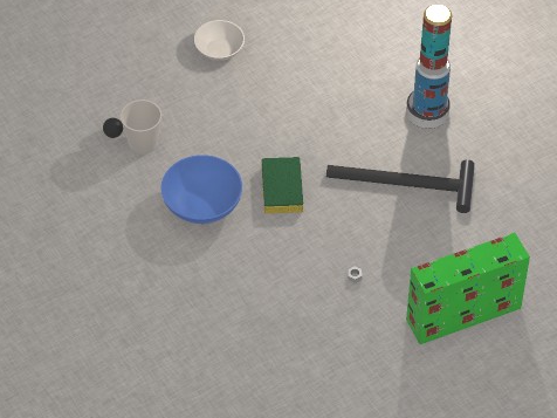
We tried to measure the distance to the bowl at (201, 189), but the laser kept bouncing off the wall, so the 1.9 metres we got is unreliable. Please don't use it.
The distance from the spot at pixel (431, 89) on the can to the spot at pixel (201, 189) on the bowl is 0.48 metres.
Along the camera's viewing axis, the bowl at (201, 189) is 3.93 metres out.
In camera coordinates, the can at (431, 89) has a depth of 3.93 metres.
